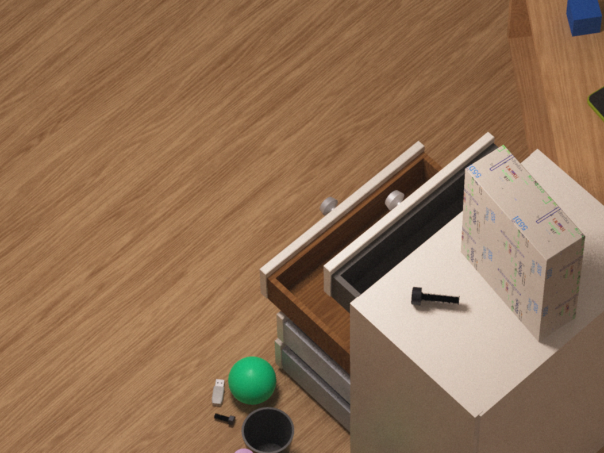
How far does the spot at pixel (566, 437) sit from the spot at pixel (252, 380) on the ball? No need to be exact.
Roughly 0.4 meters
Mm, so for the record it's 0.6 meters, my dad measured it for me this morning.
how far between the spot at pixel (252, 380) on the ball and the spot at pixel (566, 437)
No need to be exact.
0.6 meters
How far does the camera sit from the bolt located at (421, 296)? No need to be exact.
Roughly 5.4 meters
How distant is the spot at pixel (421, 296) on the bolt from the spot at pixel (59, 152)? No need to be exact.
Roughly 1.1 meters
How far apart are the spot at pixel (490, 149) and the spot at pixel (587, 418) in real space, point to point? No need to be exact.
Roughly 0.5 meters
